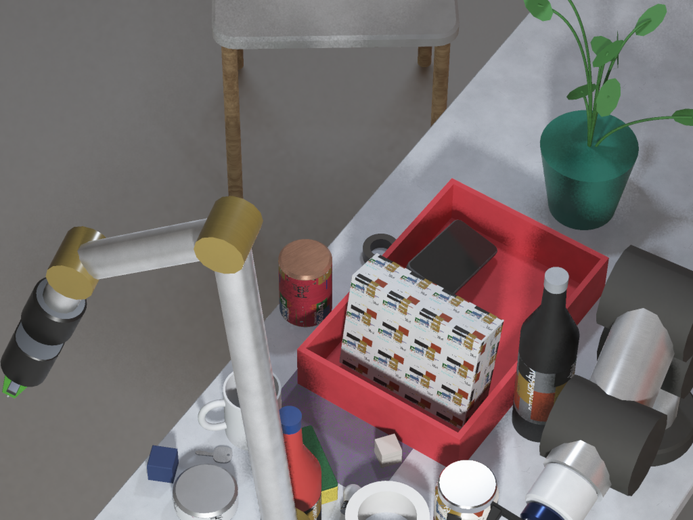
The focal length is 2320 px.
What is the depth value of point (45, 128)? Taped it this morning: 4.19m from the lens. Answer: 4.19m
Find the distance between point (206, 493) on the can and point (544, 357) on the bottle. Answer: 0.43m
